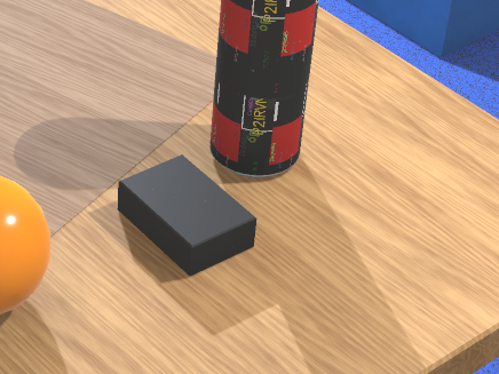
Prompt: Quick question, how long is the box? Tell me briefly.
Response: That's around 0.072 m.

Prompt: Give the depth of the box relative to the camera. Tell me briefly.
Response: I'd estimate 0.852 m.

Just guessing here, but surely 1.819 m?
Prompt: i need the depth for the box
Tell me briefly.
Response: Around 0.852 m.

